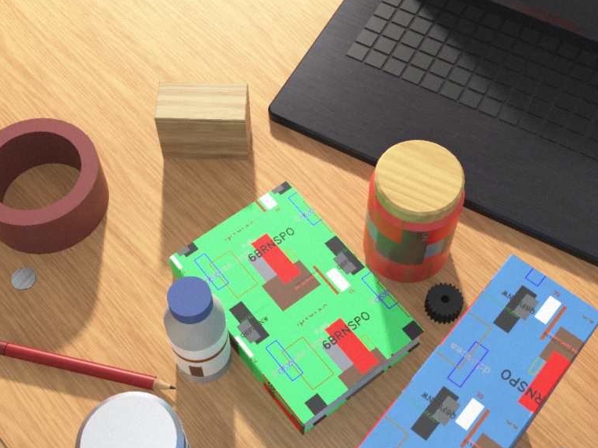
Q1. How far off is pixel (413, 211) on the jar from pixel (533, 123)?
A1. 216 mm

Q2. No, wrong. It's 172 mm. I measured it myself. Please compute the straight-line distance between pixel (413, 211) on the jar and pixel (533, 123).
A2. 172 mm

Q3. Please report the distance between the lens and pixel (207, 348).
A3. 521 mm

